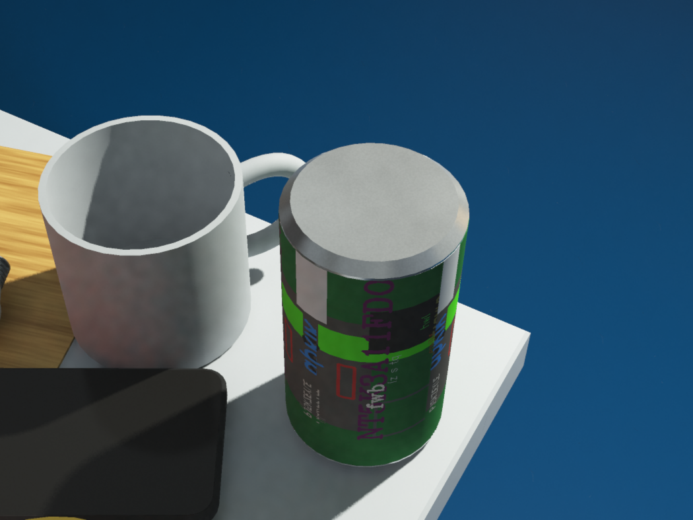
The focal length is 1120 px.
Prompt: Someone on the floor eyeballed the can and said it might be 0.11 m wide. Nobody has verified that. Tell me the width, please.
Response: 0.063 m wide.

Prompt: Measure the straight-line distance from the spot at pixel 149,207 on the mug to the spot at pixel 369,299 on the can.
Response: Looks like 0.176 m.

